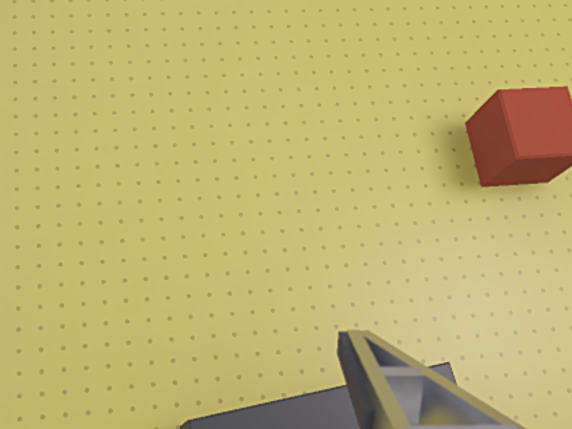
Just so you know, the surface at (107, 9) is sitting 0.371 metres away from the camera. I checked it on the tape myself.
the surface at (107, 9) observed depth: 0.371 metres
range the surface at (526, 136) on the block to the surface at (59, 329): 0.237 metres
